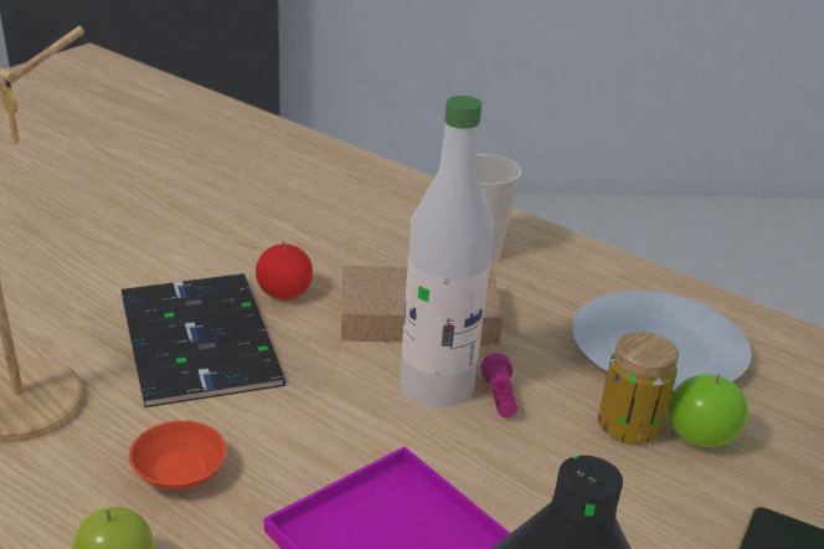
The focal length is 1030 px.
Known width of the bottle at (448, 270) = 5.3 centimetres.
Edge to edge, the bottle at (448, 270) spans 5.3 centimetres.
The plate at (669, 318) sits 84.2 centimetres from the camera.
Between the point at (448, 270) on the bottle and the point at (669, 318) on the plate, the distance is 25.7 centimetres.
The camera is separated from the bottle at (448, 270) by 68.3 centimetres.
